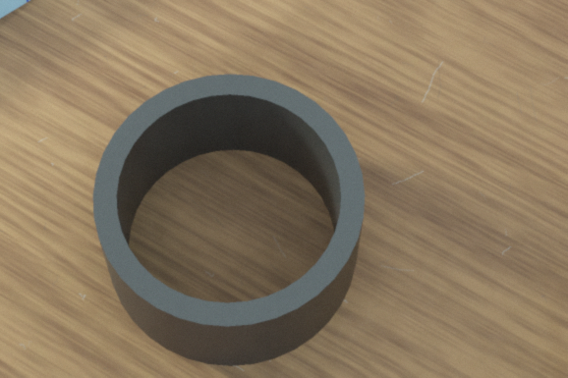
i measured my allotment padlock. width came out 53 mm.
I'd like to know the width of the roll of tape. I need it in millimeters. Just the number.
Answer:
90
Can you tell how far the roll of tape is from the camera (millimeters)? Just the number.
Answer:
538
